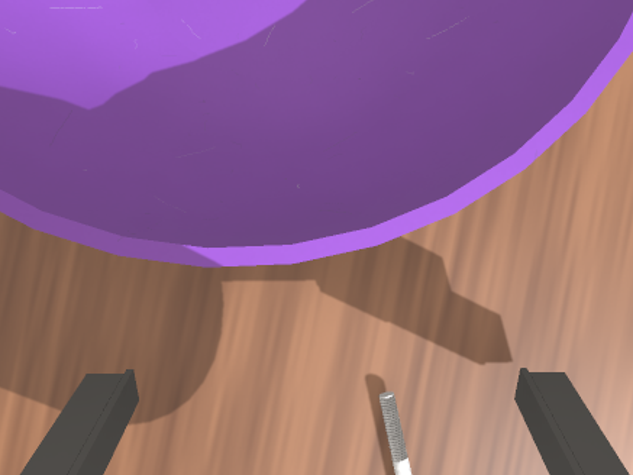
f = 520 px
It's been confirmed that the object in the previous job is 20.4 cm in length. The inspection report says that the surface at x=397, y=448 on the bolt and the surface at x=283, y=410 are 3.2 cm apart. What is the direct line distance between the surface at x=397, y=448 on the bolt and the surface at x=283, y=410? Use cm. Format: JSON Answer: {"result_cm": 3.2}
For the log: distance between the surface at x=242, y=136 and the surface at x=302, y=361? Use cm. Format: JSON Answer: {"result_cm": 6.1}
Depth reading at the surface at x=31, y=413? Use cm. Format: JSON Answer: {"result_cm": 14.2}
